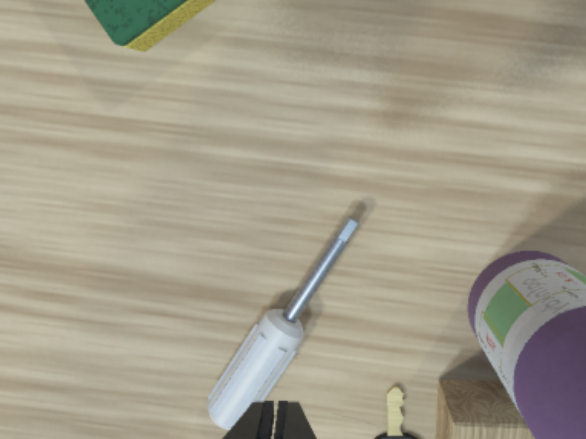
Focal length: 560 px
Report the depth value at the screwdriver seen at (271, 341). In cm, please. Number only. 24.1
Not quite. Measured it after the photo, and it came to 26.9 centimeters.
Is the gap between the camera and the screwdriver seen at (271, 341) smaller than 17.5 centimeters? Nope
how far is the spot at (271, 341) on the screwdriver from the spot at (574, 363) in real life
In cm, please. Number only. 13.7
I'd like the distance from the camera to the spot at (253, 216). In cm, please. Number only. 28.1
